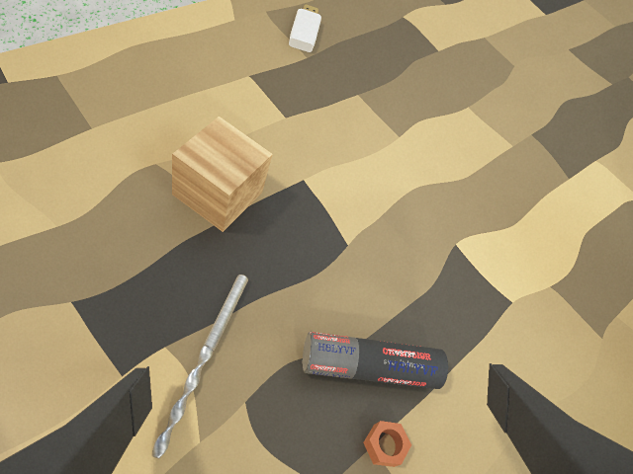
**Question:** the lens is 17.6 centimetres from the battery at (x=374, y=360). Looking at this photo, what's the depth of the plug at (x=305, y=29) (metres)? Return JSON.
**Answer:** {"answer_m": 0.267}

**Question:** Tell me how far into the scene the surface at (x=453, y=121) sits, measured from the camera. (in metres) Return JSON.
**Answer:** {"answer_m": 0.268}

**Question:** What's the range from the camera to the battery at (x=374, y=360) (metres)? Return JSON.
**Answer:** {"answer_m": 0.176}

